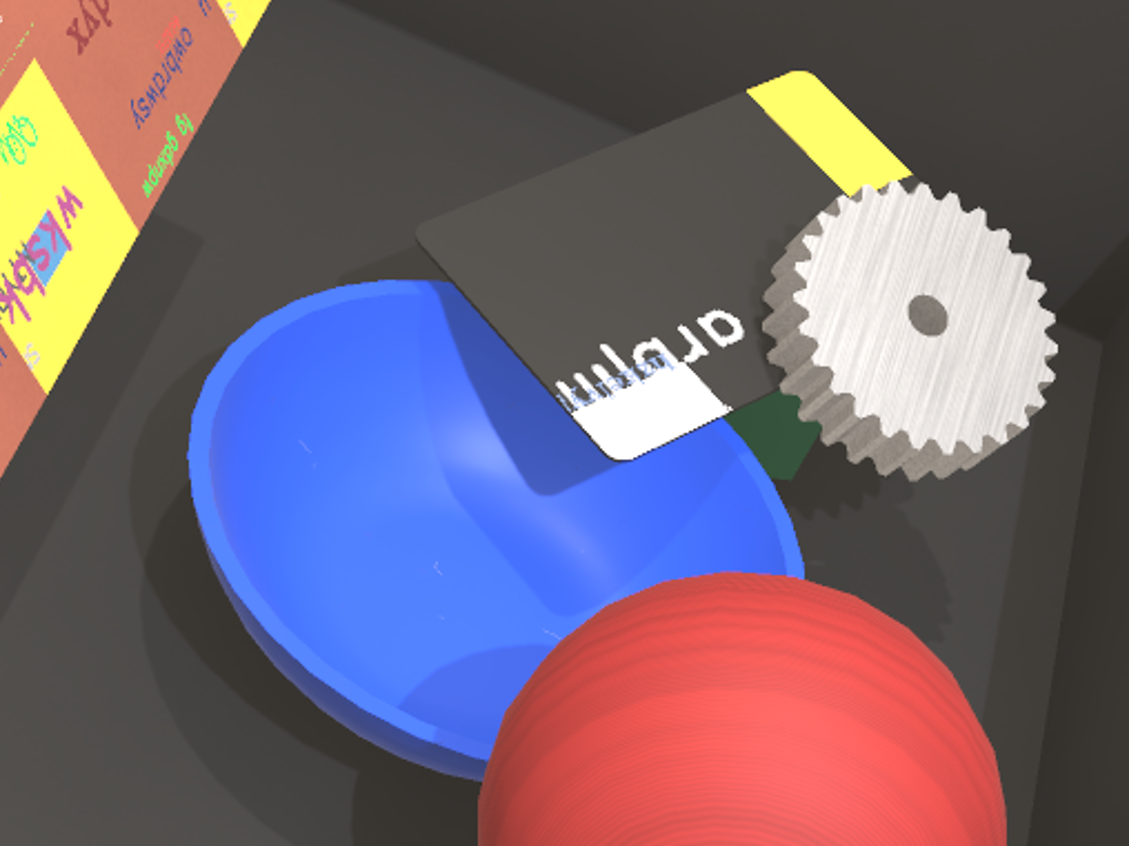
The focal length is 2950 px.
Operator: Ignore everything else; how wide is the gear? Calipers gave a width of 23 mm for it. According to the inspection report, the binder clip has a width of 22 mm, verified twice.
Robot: 23 mm
